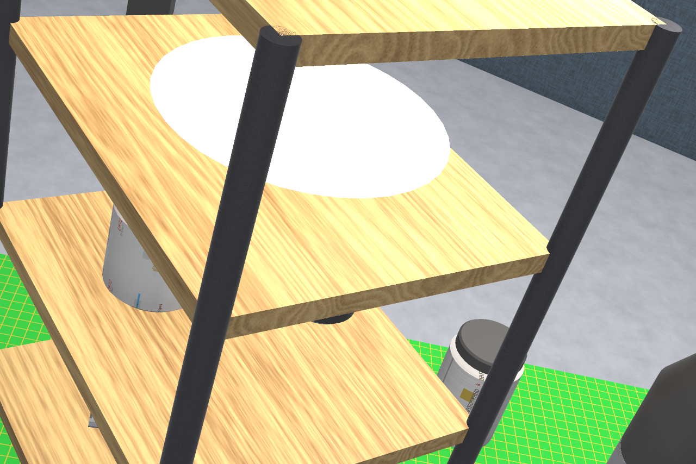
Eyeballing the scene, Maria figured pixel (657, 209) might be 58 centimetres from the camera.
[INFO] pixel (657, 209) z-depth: 302.3 centimetres.
